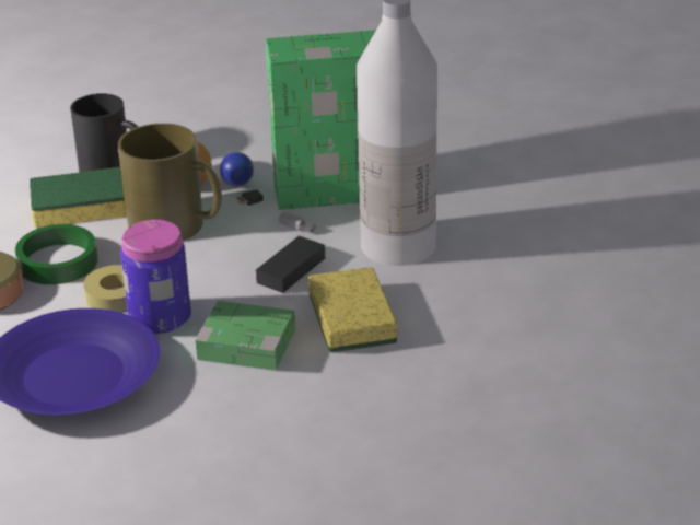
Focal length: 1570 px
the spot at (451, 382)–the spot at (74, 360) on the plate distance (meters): 0.4
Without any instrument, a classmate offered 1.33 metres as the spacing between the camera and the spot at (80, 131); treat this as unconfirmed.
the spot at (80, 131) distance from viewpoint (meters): 1.94
